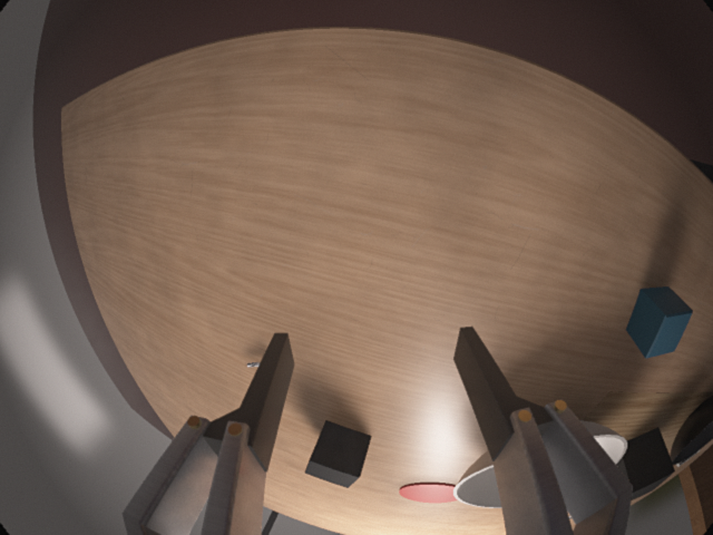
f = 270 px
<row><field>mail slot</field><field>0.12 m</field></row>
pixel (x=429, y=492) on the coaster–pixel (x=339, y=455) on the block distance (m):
0.179
